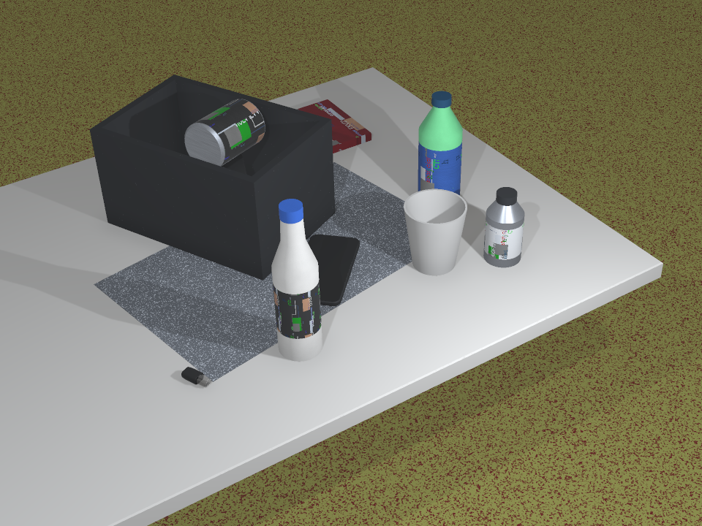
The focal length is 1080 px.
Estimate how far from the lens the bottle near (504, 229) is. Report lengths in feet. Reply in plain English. The range from the camera to the bottle near (504, 229) is 5.1 ft.
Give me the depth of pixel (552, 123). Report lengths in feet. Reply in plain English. The range from the camera to pixel (552, 123) is 10.8 ft.
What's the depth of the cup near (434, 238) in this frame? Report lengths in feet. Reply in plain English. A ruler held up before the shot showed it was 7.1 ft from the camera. The range from the camera to the cup near (434, 238) is 7.1 ft.
